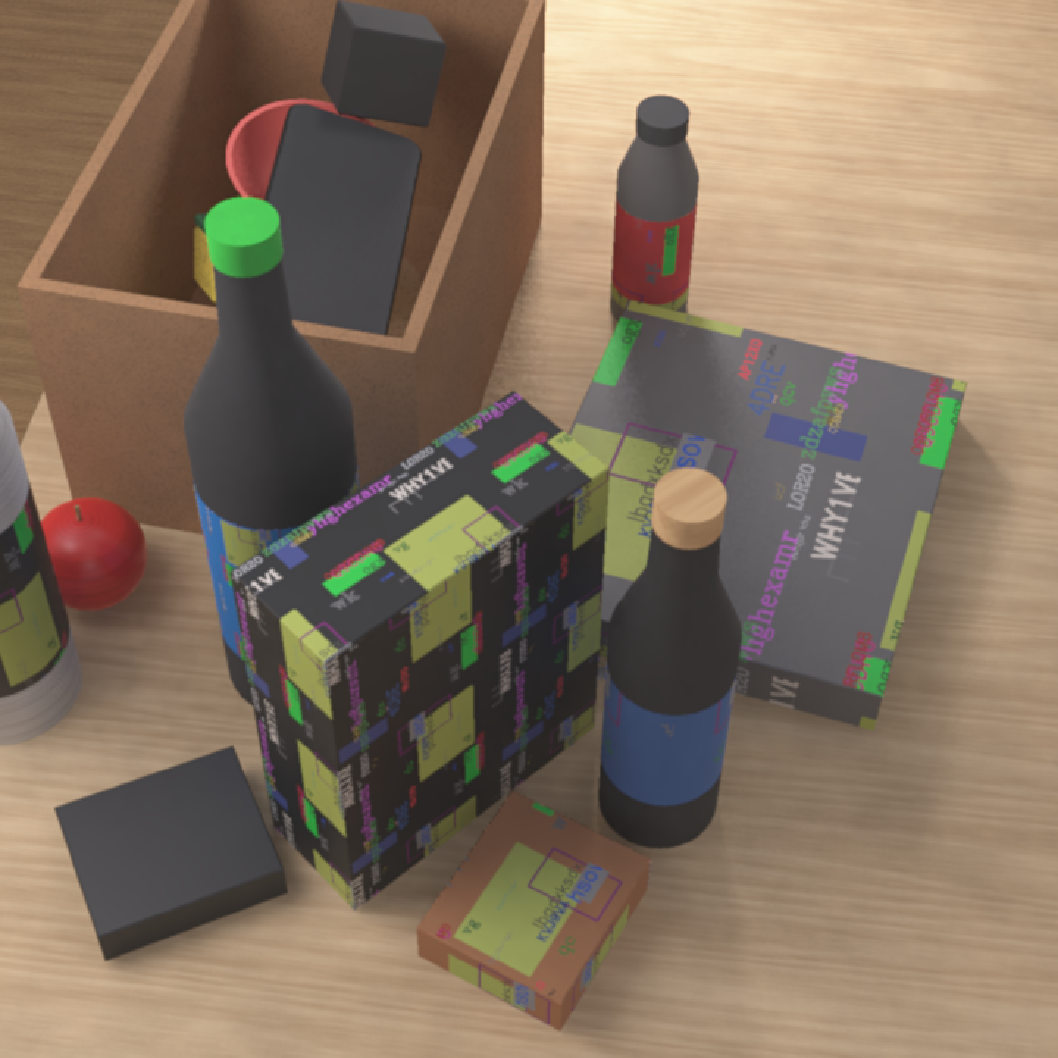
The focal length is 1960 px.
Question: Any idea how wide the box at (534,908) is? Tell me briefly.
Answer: The box at (534,908): about 81 millimetres.

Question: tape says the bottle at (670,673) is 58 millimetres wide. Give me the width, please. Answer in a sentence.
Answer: The stated value is 58 millimetres.

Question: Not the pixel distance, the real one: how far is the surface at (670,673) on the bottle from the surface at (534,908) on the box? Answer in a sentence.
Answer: I get 140 millimetres.

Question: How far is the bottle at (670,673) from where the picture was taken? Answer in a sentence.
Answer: It's 859 millimetres away.

